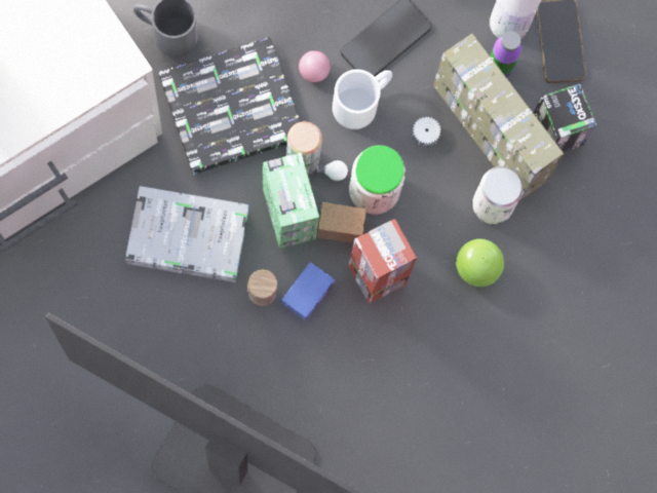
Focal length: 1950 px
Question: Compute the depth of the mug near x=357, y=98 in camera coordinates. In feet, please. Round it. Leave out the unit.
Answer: 10

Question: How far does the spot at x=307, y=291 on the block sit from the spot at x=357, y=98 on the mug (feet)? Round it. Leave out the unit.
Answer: 1

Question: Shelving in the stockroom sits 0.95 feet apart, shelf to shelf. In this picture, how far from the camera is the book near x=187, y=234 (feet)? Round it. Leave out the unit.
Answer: 10

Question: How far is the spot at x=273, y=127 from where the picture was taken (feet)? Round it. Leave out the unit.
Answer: 10

